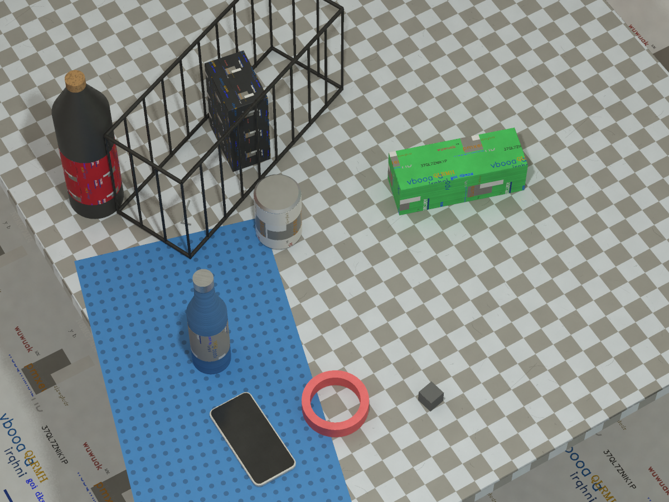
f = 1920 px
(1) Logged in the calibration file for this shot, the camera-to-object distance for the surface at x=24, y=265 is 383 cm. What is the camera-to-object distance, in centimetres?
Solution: 383 cm
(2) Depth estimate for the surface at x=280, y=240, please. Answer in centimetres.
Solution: 302 cm
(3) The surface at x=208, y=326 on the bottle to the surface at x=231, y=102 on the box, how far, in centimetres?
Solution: 39 cm
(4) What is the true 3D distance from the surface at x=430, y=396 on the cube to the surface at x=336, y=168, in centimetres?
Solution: 46 cm
